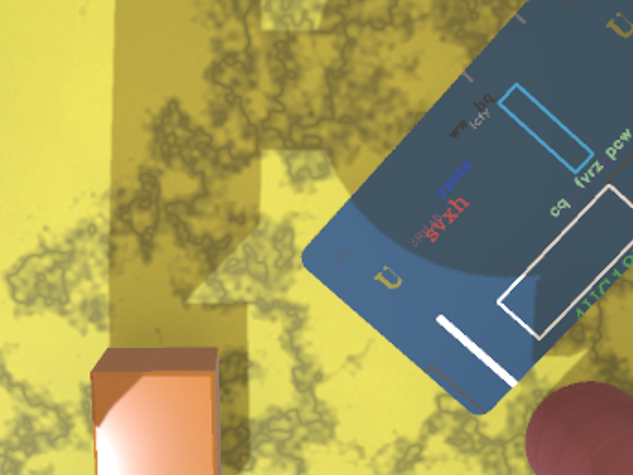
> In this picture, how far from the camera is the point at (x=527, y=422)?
approximately 167 mm
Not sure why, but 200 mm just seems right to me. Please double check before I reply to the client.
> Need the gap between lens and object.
approximately 167 mm
